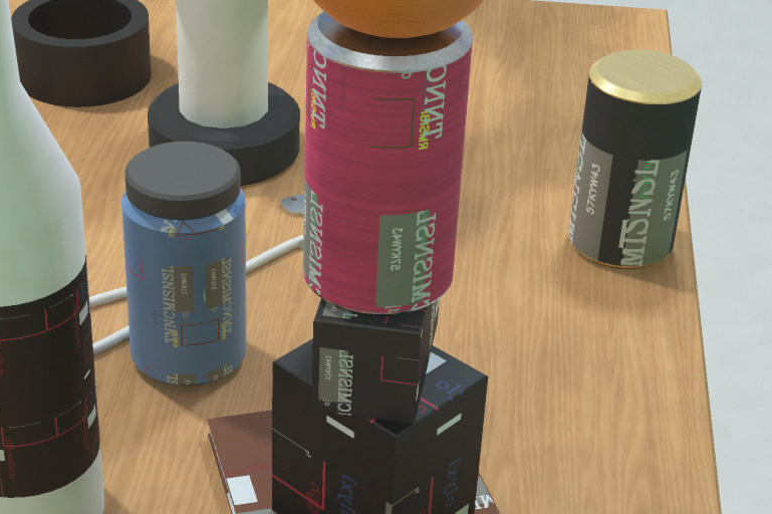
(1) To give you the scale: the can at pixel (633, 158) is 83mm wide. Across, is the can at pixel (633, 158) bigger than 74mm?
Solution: Yes
